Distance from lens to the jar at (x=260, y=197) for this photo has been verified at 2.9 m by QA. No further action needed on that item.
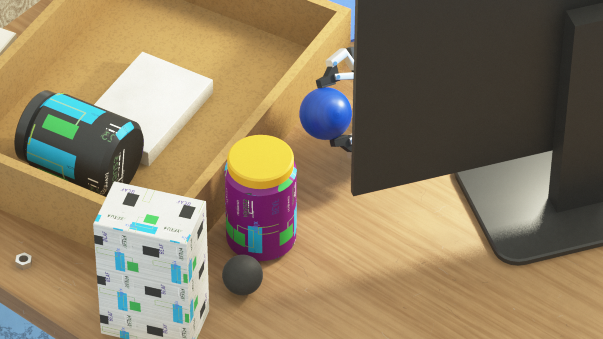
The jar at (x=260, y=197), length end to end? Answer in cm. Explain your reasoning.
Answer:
Depth ~ 290.0 cm (from the question)
Edge pixels: (260, 134), (260, 260)
Size in the image = 260 - 134 = 126 px
Focal length ~ 2760 px
Physical size = depth * size in the image / focal length = 290.0 * 126 / 2760 = 13.2 cm
